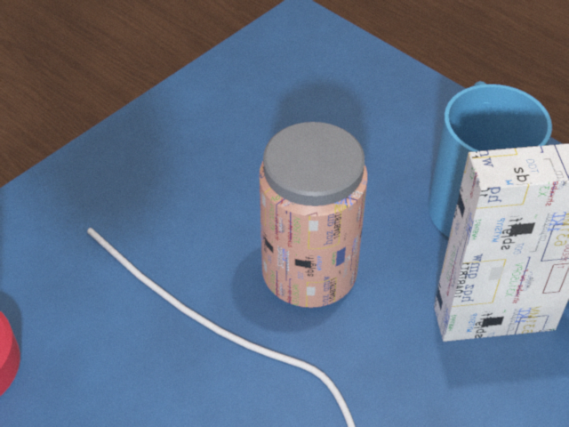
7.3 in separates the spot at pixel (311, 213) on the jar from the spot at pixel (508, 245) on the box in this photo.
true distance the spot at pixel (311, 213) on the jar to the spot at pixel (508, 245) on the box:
7.3 in
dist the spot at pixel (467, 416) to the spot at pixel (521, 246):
7.3 in
